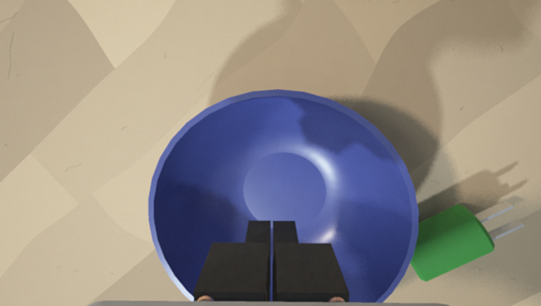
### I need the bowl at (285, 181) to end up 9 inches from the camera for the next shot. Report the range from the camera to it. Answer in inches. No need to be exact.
8 inches.

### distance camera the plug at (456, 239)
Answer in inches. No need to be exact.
7 inches.

